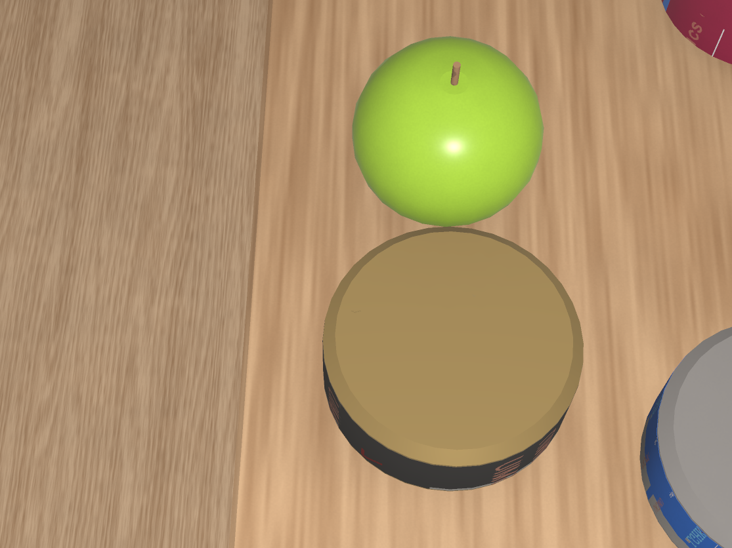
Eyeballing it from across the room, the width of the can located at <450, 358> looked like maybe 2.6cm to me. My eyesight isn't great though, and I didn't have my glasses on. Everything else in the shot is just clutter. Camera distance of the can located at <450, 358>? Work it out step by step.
True size ~ 8.4 cm
Edge pixels: (323, 359), (582, 359)
Size in the image = 582 - 323 = 259 px
Focal length ~ 1310 px
Depth = focal length * true size / size in the image = 1310 * 8.4 / 259 = 42.5 cm
